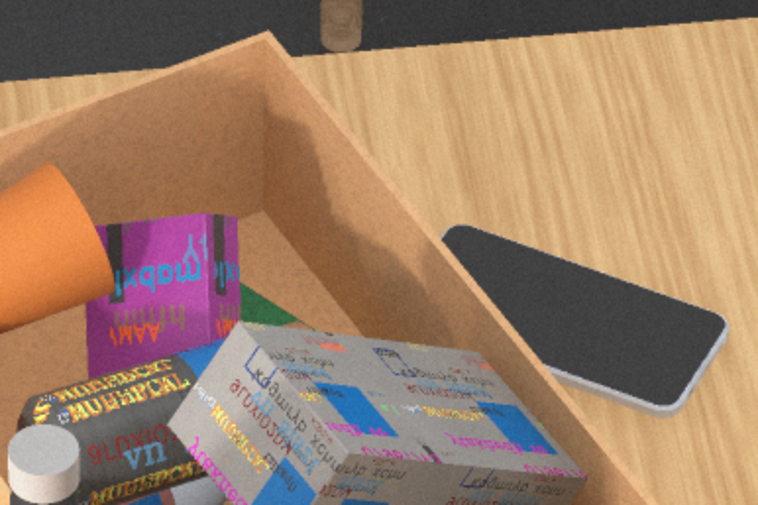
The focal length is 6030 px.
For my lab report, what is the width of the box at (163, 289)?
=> ~0.07 metres
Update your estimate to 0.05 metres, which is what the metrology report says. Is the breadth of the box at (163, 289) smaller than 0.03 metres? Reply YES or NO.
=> NO
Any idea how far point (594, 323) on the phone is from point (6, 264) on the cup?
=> ~0.23 metres
